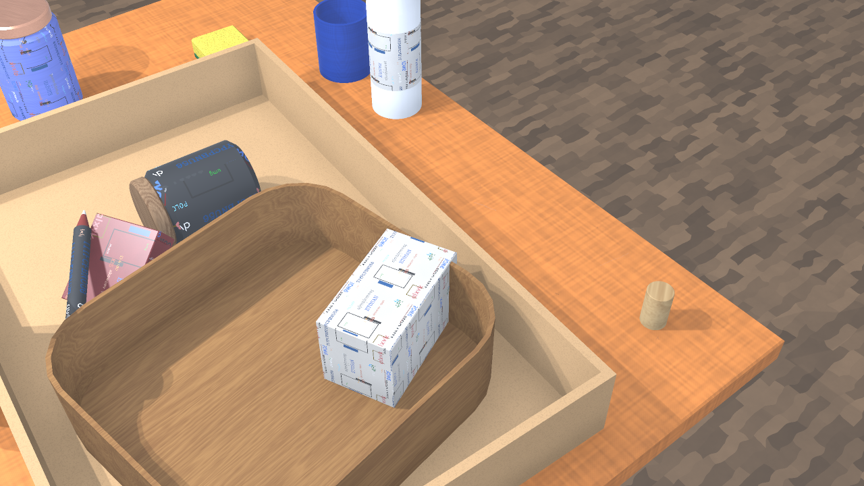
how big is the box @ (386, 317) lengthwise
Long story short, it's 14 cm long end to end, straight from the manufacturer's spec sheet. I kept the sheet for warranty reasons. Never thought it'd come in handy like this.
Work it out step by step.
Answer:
Real span ≈ 14.0 cm (given)
Answer: 14.0 cm
